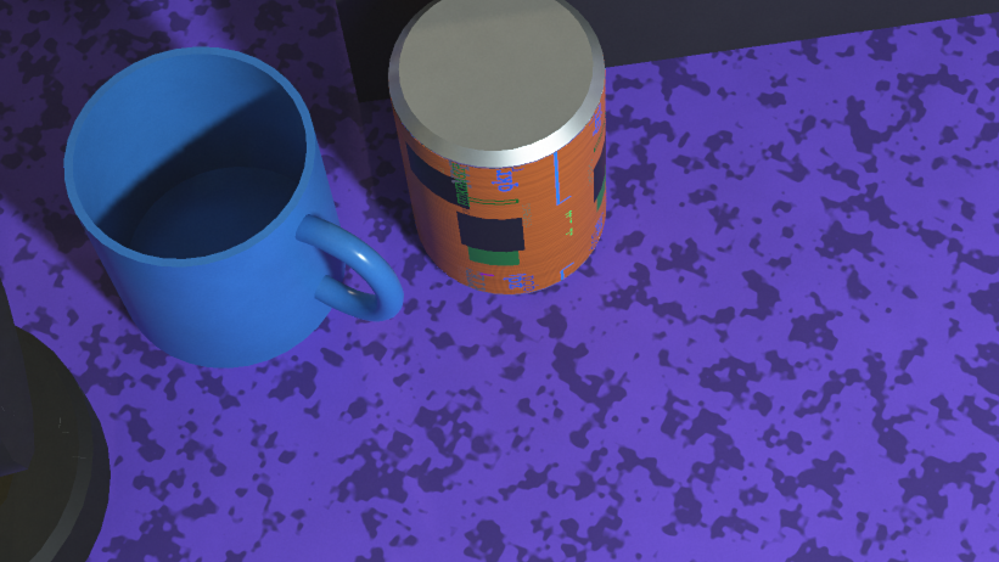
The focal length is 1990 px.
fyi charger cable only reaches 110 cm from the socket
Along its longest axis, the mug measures 12.2 cm.
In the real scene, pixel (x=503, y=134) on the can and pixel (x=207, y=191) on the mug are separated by 16.5 cm, point to point.
